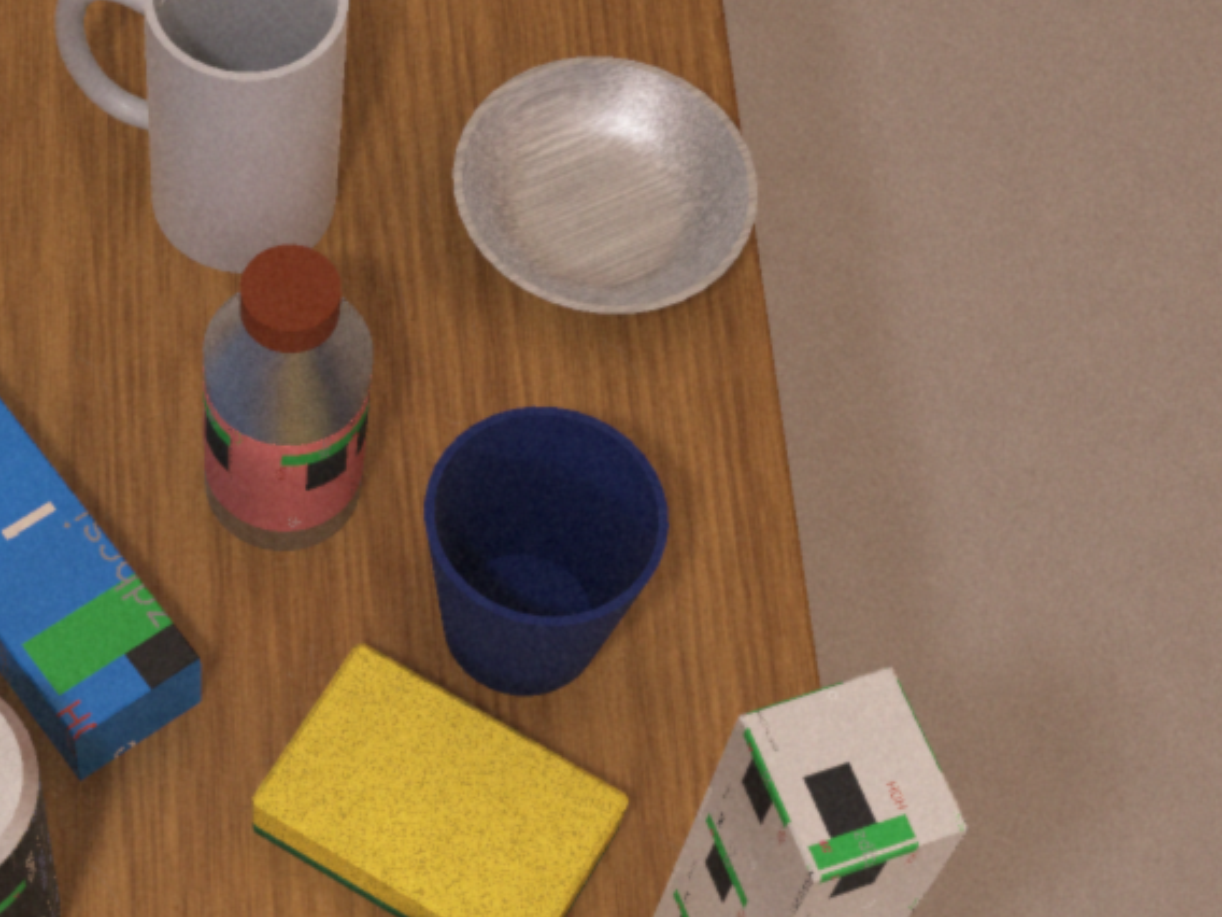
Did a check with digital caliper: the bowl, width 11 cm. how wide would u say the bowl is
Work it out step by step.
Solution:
Real size: about 11.0 cm (given)
No estimate is needed, so the answer is 11.0 cm.
